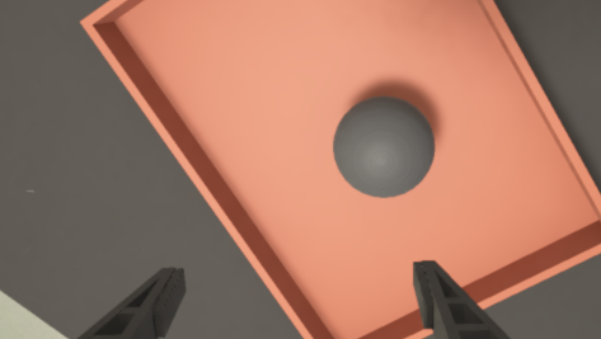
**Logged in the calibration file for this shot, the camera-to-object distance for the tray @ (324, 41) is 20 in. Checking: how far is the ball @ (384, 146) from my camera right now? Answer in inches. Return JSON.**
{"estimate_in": 17.4}

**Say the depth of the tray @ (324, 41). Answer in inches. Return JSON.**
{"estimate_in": 20}

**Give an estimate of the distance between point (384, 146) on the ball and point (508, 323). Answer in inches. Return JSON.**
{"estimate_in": 10}

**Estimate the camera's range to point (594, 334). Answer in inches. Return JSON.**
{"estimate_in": 21.9}

